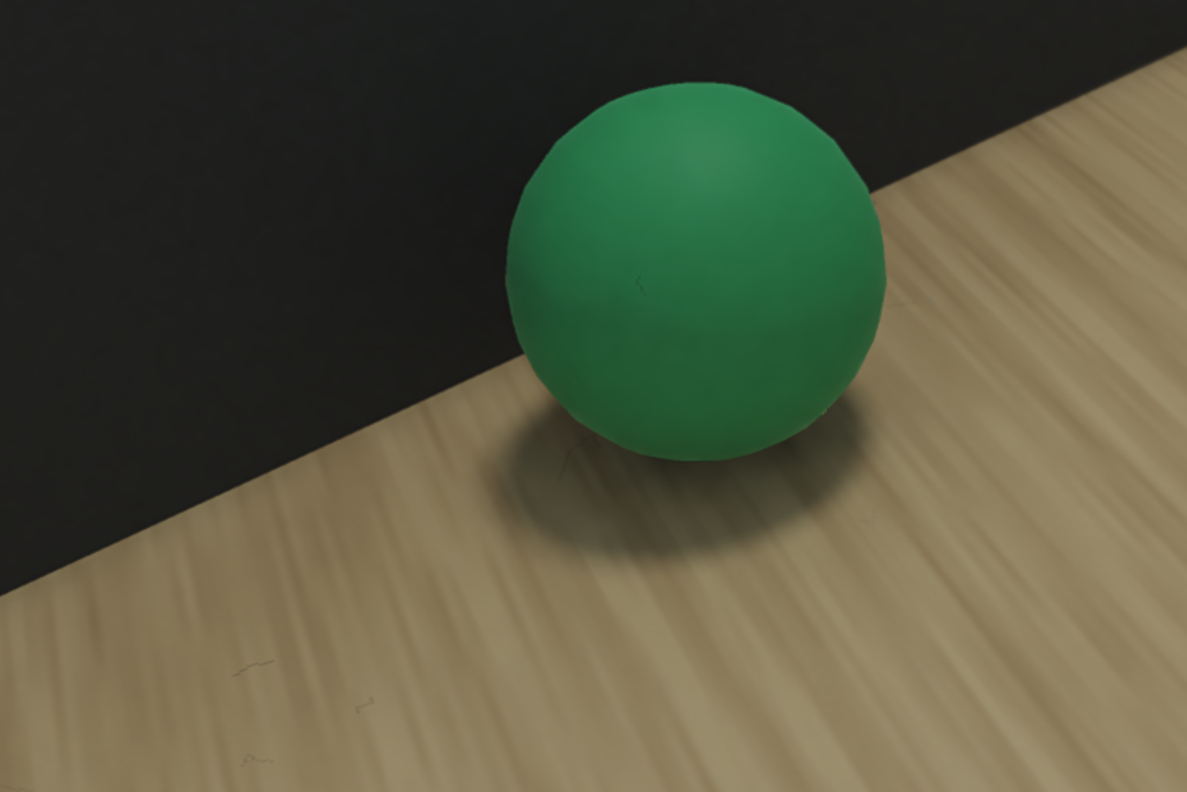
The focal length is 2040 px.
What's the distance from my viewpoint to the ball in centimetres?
about 19.6 centimetres
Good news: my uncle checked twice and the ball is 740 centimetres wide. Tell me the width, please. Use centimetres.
It looks closer to 3.8 centimetres, so I'd double-check that 740 centimetres.
